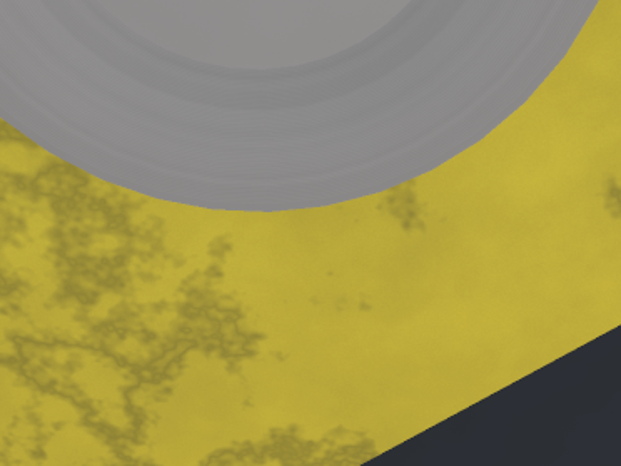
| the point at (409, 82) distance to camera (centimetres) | 34 |
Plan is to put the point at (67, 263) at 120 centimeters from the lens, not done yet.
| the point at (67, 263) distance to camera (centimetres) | 39 |
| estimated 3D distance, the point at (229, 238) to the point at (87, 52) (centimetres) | 9 |
